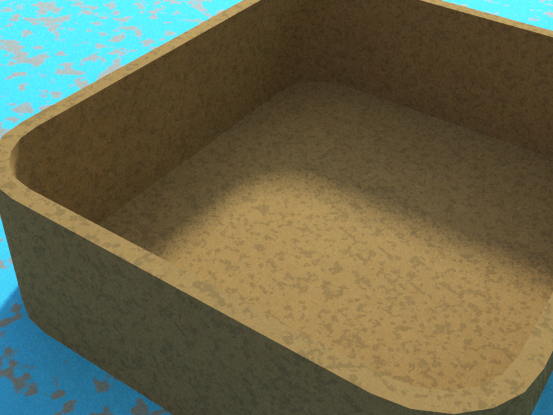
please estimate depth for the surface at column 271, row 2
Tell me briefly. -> Estimated at 39.9 cm.
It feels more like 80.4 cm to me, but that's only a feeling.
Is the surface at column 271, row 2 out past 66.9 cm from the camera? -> nope
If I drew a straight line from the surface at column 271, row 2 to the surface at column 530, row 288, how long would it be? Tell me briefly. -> Looks like 20.1 cm.
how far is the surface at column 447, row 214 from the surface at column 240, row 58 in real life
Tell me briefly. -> 13.6 cm
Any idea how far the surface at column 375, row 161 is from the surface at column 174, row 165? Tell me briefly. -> Roughly 10.5 cm in a straight line.
